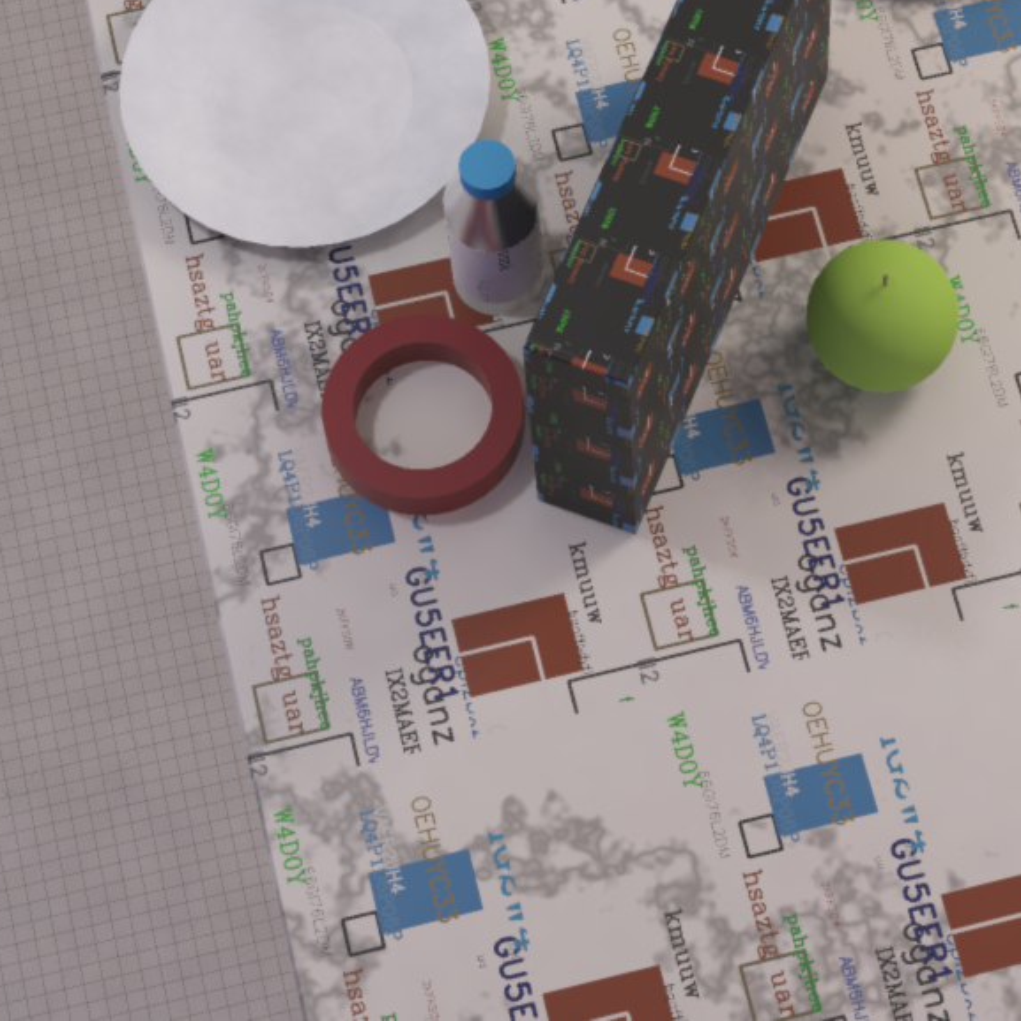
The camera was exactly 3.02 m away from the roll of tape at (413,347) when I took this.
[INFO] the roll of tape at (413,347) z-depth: 3.02 m
